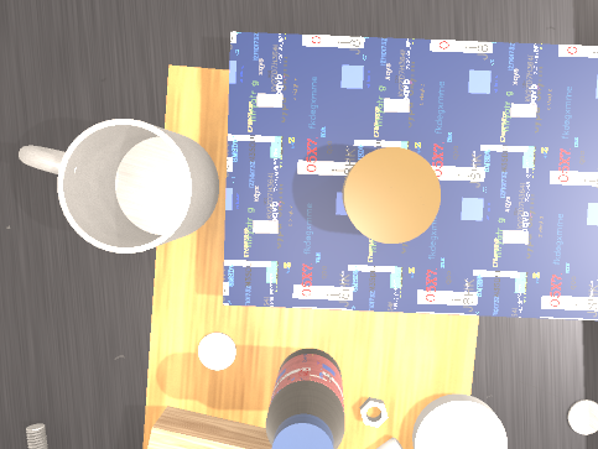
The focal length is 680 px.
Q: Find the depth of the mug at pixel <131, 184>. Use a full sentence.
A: Along the camera's viewing axis, the mug at pixel <131, 184> is 439 mm out.
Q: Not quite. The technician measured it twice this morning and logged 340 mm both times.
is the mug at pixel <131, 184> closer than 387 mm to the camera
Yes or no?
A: yes
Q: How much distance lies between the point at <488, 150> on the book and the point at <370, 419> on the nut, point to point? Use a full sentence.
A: In the real scene, the point at <488, 150> on the book and the point at <370, 419> on the nut are separated by 146 mm, point to point.
